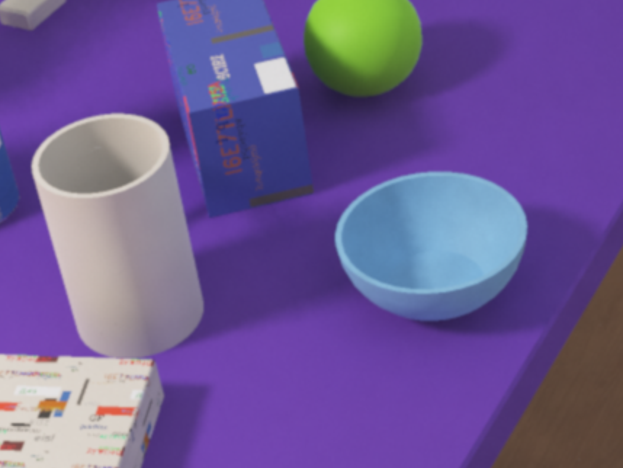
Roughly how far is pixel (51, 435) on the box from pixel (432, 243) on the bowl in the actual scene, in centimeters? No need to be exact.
~24 cm
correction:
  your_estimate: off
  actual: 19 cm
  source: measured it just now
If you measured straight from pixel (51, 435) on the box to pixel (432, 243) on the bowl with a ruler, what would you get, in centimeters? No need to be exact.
19 cm
